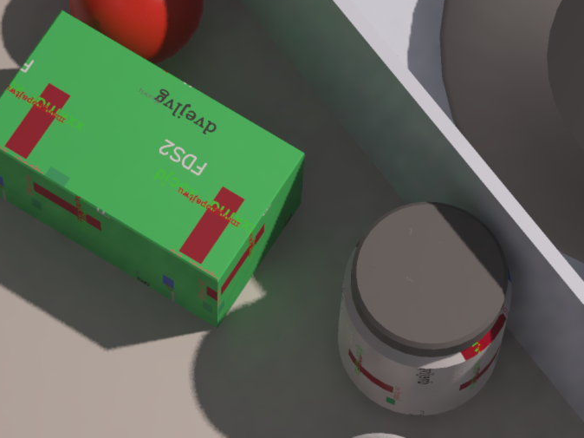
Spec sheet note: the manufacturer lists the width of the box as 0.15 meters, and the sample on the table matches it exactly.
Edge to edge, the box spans 0.15 meters.
